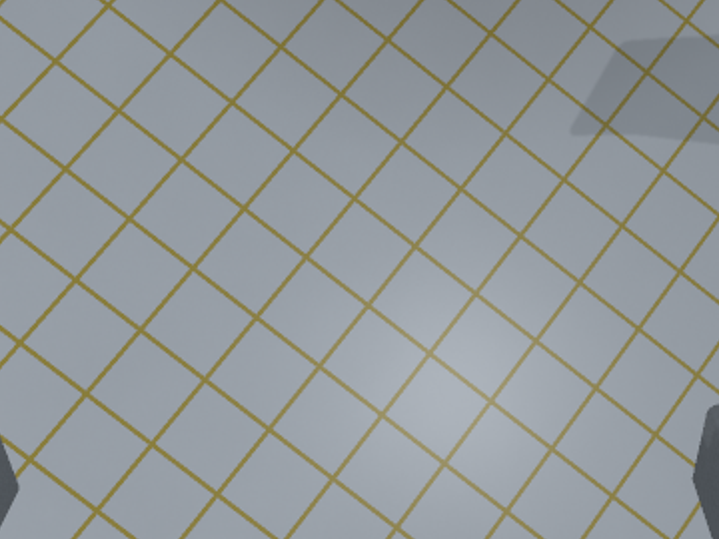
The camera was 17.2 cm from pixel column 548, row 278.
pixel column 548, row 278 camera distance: 17.2 cm
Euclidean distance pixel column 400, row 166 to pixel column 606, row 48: 4.8 cm
